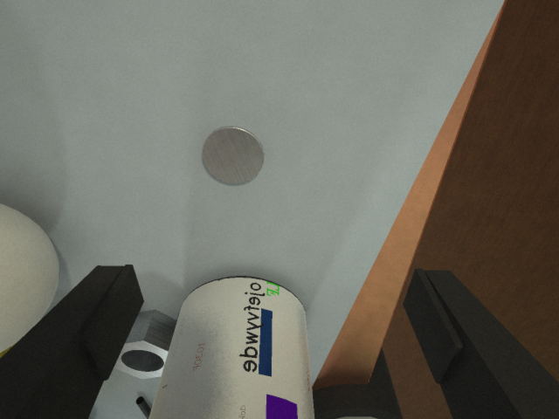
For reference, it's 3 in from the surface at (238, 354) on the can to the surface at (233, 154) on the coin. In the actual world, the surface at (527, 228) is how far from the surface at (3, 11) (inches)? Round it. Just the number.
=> 61
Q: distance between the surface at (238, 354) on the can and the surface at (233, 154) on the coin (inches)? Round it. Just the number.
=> 3
